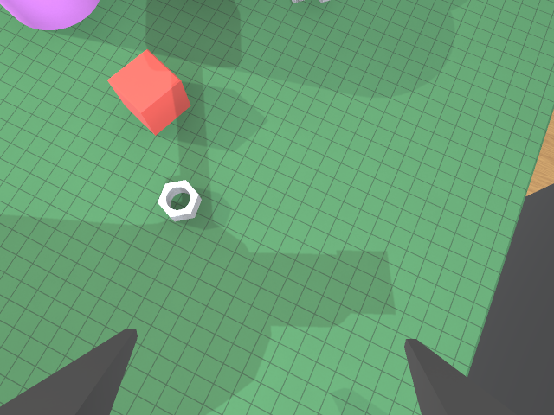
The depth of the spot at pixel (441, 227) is 216 mm.
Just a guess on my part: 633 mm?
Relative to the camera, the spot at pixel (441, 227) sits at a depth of 216 mm.
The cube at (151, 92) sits 206 mm from the camera.
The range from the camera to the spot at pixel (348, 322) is 202 mm.
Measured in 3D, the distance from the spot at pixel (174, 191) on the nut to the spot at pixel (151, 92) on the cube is 54 mm.
